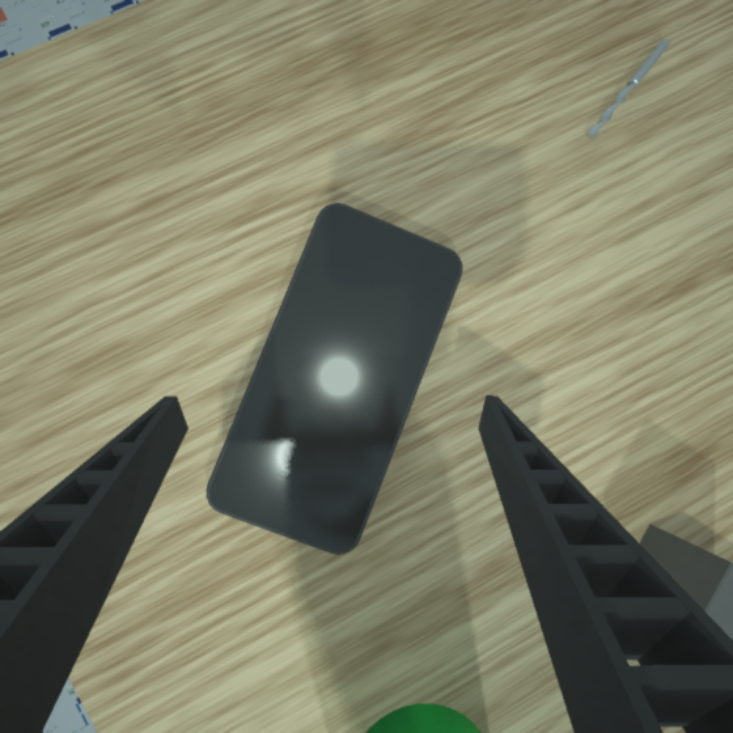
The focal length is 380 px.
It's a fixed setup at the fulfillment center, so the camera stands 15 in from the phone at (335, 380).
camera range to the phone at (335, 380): 15 in
